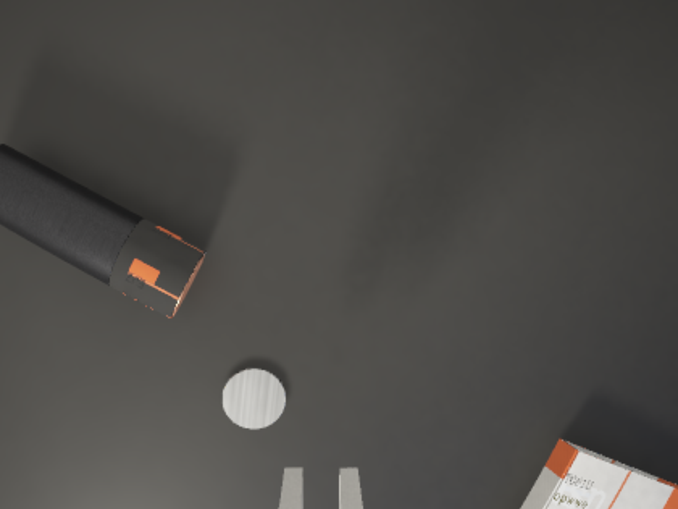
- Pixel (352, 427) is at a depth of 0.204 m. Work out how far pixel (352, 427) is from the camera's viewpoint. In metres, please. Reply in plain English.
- The camera is separated from pixel (352, 427) by 0.204 m.
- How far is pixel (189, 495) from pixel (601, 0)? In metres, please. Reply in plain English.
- Going straight from pixel (189, 495) to pixel (601, 0) covers 0.317 m.
